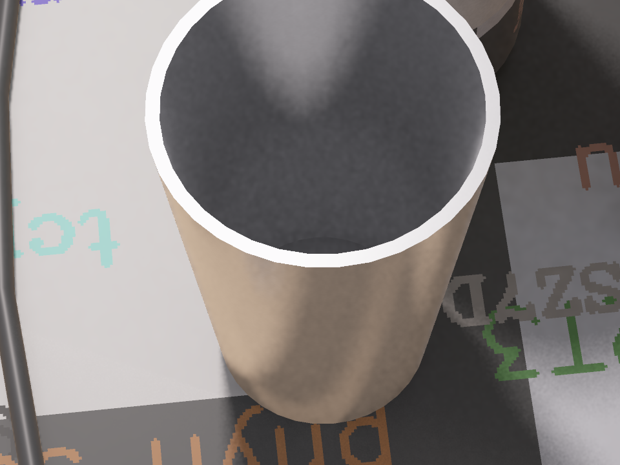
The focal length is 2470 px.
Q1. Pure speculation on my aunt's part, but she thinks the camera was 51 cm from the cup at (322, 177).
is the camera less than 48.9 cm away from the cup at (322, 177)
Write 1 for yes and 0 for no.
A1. 0

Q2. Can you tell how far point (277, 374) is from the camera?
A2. About 56.9 cm.

